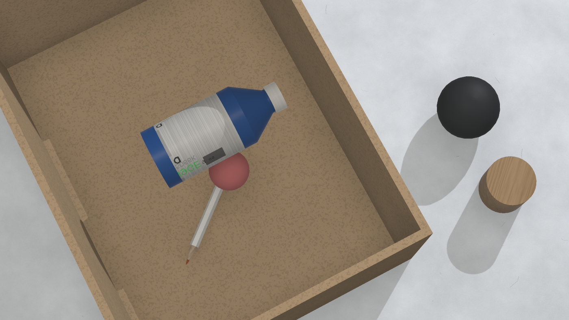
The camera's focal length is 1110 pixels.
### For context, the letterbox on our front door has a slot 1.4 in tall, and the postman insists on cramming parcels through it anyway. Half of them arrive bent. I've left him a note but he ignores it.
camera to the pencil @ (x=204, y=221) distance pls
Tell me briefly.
Close to 46.3 in.

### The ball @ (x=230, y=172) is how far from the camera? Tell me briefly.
Close to 45.1 in.

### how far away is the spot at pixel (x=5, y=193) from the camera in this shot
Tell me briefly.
47 in, roughly.

